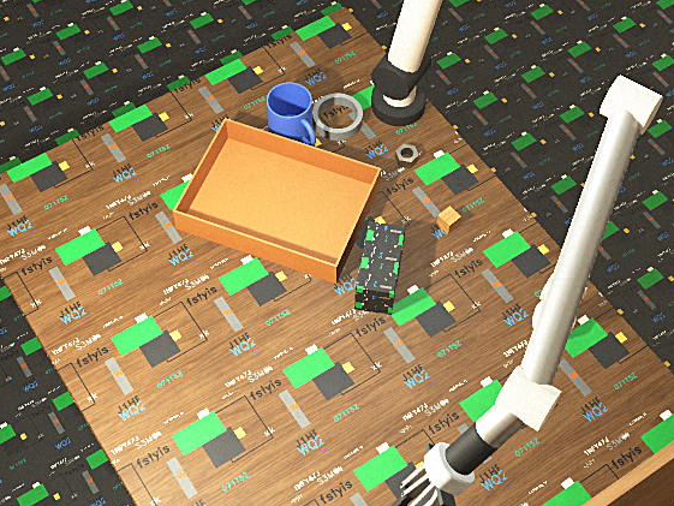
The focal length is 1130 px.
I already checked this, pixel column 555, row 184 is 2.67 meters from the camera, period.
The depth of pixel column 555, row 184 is 2.67 meters.
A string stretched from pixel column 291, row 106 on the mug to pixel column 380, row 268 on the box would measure 0.38 meters.
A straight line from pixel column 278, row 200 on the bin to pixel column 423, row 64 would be 0.34 meters long.
